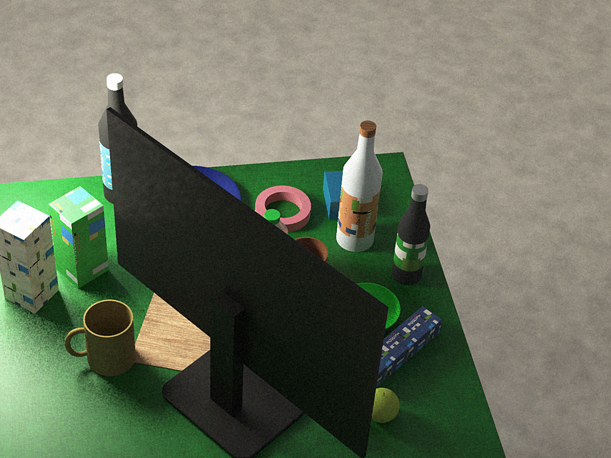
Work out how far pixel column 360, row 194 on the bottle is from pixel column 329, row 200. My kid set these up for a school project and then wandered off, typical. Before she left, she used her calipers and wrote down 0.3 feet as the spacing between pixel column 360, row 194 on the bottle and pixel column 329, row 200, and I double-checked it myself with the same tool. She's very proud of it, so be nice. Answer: 0.3 feet
